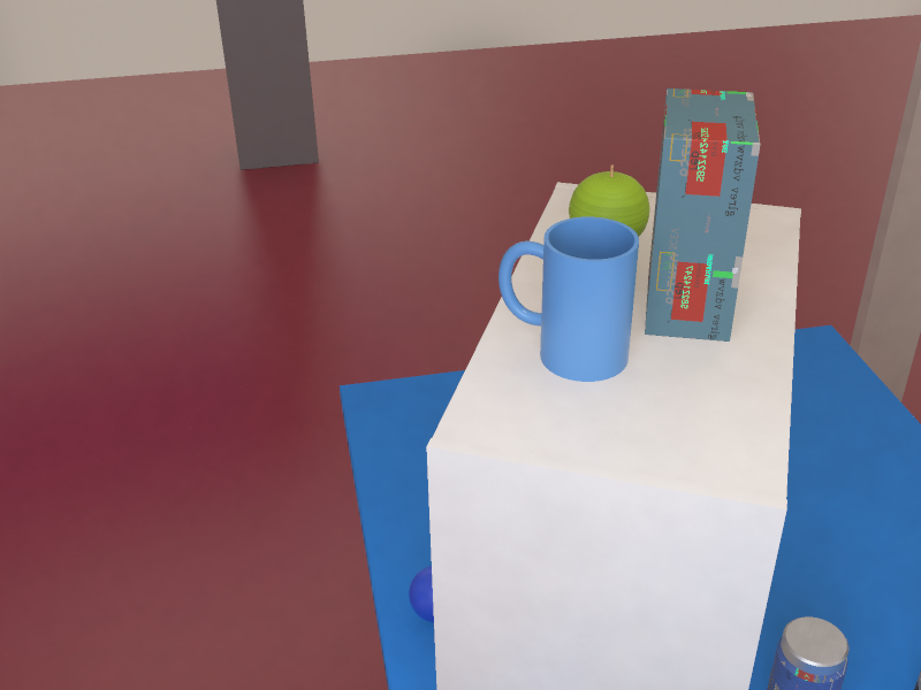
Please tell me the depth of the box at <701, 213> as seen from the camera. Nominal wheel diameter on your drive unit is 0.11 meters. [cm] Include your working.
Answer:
Real size ≈ 18.6 cm
Edges: (691, 337), (715, 91)
Apparent size = √((715 - 691)² + (337 - 91)²) = 247 px
Focal length ≈ 1050 px
Depth = focal length × real size / apparent size = 1050 × 18.6 / 247 = 79.1 cm
